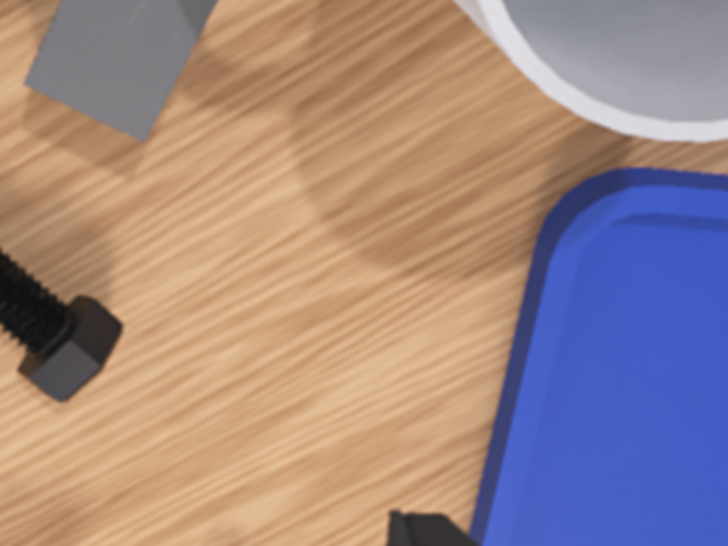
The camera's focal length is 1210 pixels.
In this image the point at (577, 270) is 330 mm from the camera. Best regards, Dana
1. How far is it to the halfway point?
165 mm
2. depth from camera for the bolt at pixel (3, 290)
about 293 mm
